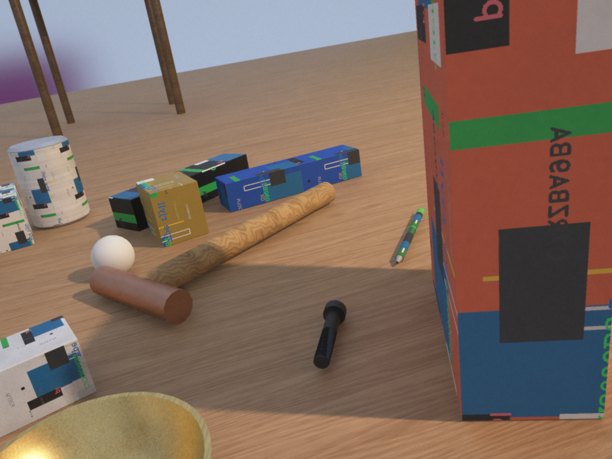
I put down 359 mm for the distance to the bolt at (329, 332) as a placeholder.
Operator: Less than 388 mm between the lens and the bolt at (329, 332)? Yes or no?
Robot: Yes
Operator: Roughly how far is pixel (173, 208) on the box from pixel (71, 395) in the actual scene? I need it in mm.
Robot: A string stretched from pixel (173, 208) on the box to pixel (71, 395) would measure 260 mm.
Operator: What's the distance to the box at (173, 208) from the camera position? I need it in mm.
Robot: The camera depth at the box at (173, 208) is 544 mm.
